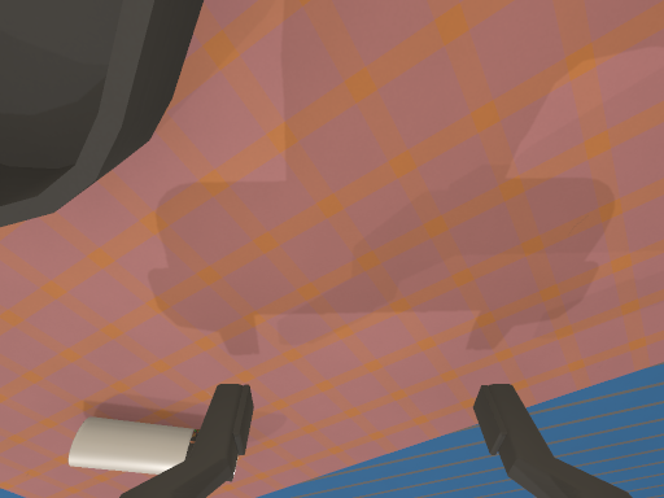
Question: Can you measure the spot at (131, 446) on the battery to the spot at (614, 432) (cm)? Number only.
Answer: 22.3

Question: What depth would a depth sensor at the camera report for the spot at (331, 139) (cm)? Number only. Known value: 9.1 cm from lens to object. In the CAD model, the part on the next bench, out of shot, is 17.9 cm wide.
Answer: 9.1

